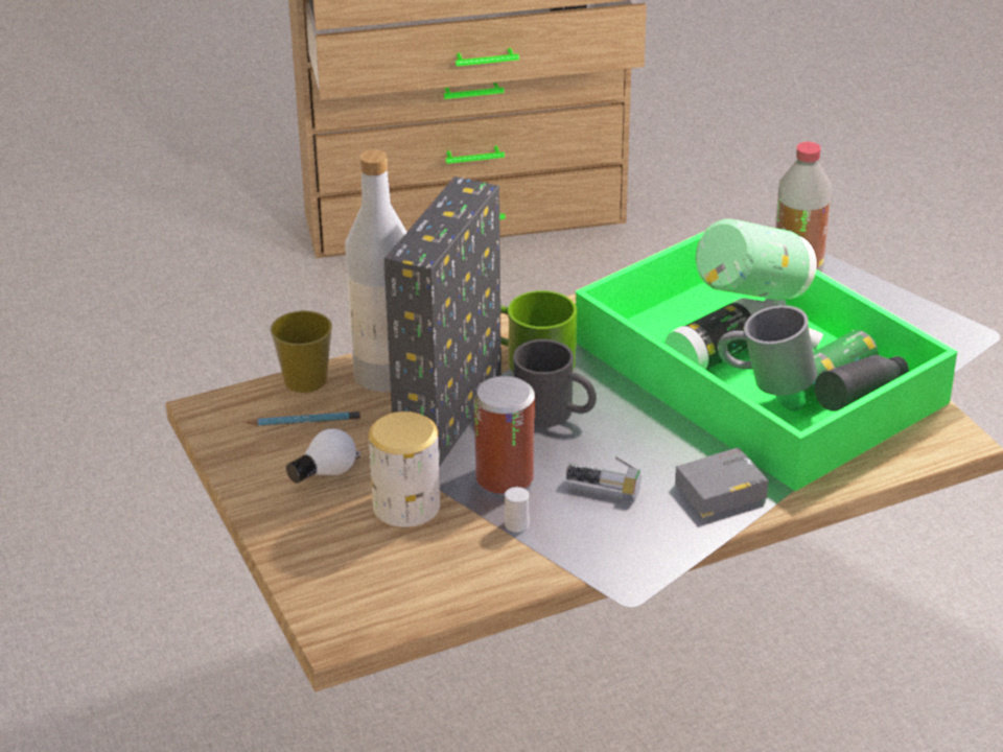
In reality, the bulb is 0.04m wide.
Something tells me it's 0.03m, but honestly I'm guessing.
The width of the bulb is 0.04m.
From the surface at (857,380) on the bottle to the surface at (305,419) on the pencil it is 0.64m.
